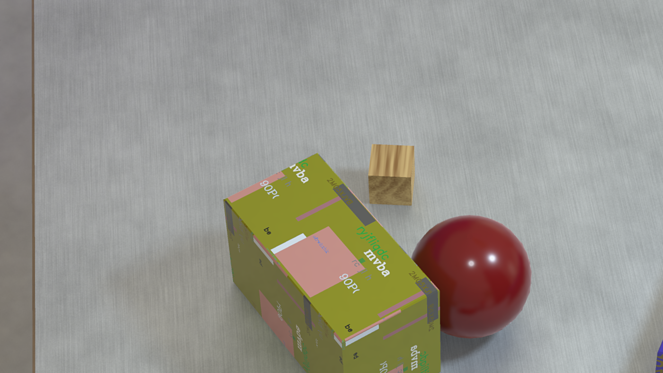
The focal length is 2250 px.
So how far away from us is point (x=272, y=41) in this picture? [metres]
about 1.48 m

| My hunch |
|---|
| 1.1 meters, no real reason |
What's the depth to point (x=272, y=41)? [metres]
about 1.48 m

